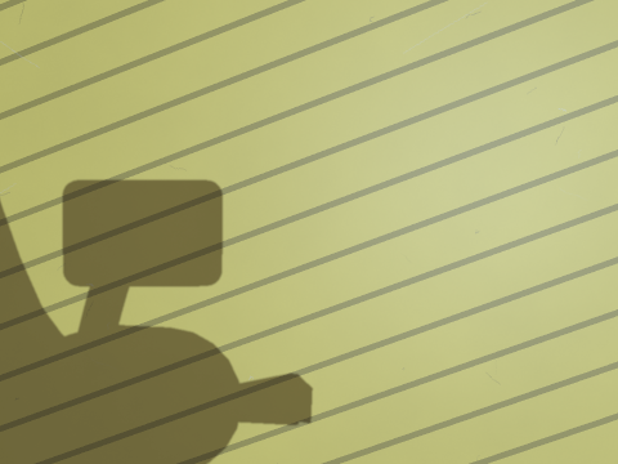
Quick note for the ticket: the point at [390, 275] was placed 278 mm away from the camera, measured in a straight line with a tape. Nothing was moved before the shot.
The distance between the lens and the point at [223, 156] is 279 mm.
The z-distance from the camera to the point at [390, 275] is 278 mm.
